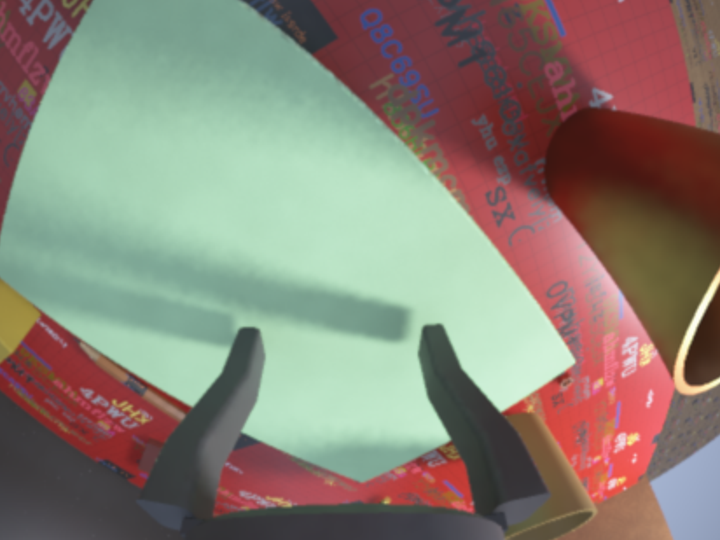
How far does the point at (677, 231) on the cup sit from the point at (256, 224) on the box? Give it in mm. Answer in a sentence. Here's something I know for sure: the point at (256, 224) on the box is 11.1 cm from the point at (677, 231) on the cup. Measured point to point, the point at (256, 224) on the box and the point at (677, 231) on the cup are 111 mm apart.
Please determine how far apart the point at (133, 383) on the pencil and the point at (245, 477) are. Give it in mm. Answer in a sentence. The distance from the point at (133, 383) on the pencil to the point at (245, 477) is 127 mm.
